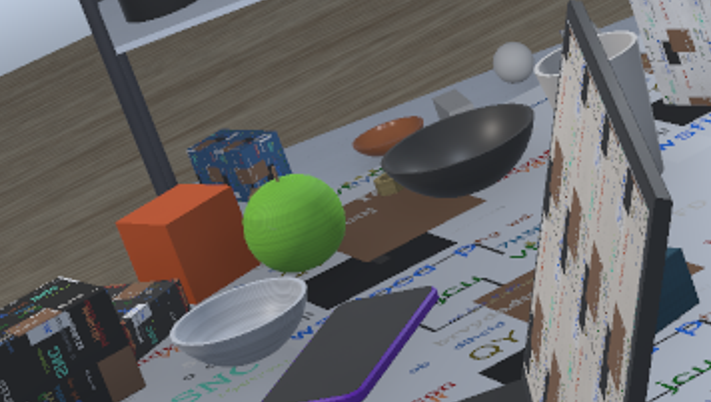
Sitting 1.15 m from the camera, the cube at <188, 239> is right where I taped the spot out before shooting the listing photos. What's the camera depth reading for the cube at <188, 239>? The depth is 1.15 m.
